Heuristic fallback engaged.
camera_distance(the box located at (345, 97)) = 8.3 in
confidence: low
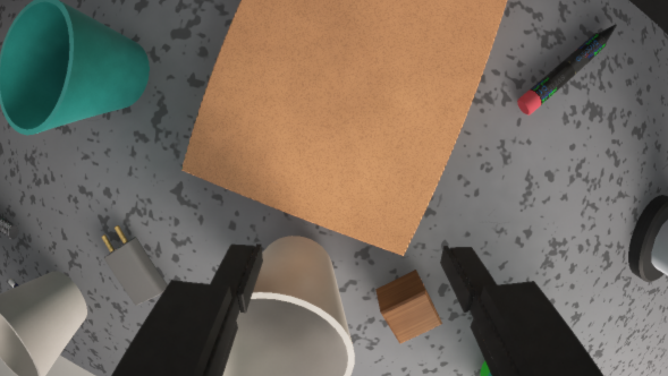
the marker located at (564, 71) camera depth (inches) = 7.1
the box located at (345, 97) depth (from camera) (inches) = 7
